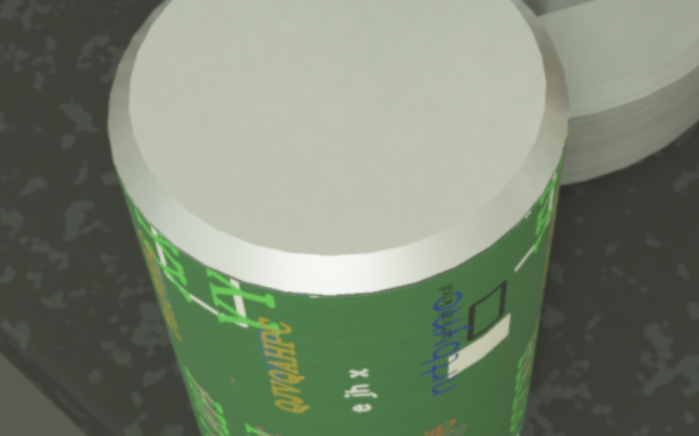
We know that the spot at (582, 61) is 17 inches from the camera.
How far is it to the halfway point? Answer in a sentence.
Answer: That would be 8.5 inches.
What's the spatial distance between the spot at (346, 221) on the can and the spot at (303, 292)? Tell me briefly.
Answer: Straight line: 0.7 inches.
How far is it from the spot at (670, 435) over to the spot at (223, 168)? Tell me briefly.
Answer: Straight line: 7.6 inches.
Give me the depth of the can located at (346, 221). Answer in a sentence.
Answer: That's 10.8 inches.
